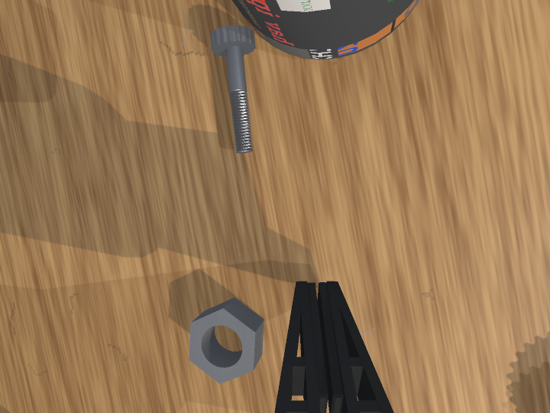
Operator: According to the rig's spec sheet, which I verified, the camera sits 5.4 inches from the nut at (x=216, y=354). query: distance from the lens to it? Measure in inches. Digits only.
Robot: 5.4
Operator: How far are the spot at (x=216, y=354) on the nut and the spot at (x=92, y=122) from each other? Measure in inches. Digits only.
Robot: 4
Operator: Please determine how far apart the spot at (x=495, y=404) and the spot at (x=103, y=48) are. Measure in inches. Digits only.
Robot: 7.4
